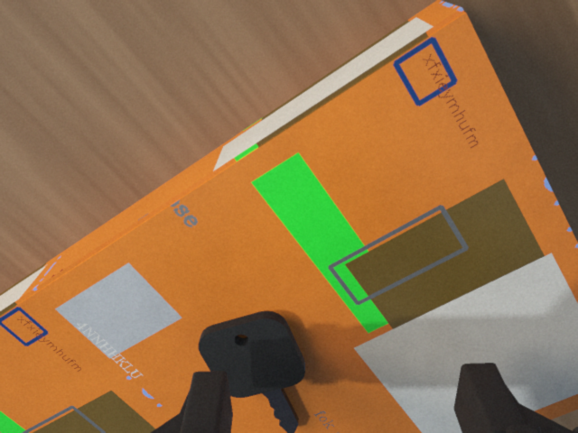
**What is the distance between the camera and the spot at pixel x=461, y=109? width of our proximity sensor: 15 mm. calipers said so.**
105 mm

